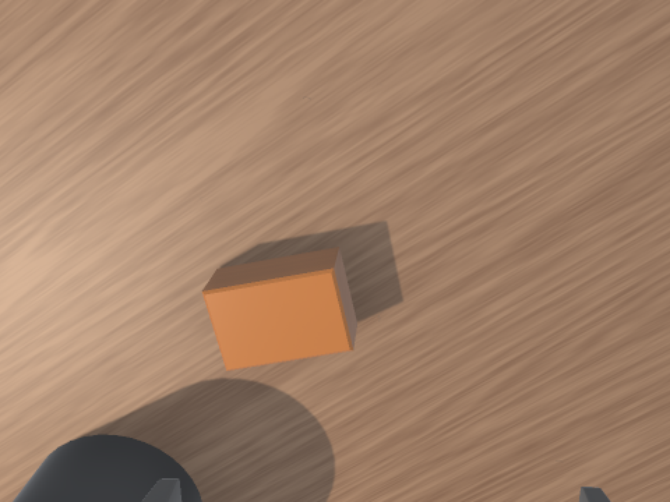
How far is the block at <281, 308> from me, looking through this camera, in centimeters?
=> 29 cm
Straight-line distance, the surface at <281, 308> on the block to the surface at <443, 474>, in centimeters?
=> 13 cm
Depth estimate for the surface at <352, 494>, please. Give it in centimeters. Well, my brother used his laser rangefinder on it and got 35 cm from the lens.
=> 35 cm
